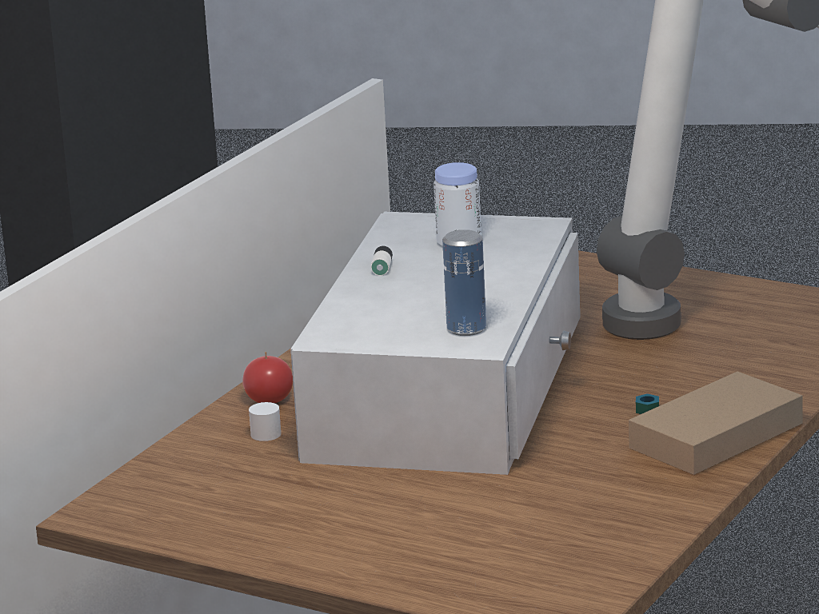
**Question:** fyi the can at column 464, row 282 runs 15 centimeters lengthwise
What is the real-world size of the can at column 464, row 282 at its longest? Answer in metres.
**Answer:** 0.15 m

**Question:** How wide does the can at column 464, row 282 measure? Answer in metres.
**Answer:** roughly 0.06 m

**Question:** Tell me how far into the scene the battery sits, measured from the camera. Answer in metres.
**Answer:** roughly 4.02 m

